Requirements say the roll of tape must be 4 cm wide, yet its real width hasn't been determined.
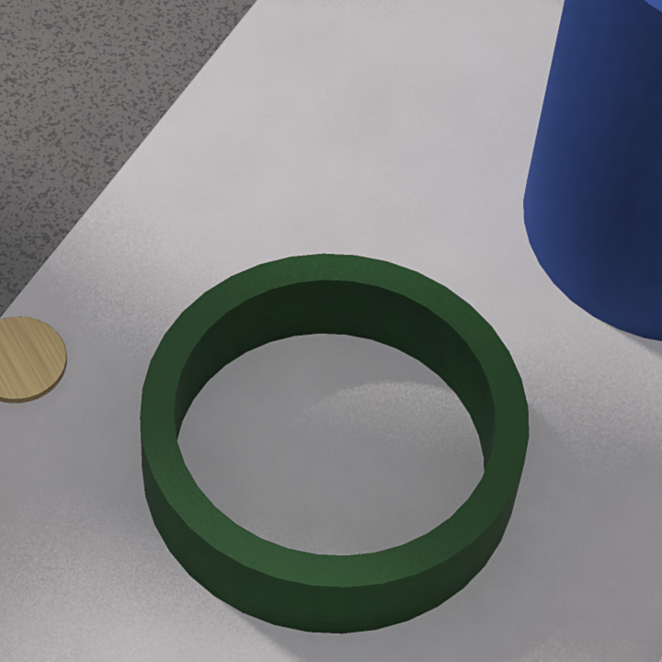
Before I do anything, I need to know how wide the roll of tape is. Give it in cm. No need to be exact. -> 9
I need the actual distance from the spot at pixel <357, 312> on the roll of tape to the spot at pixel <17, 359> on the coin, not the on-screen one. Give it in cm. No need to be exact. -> 9
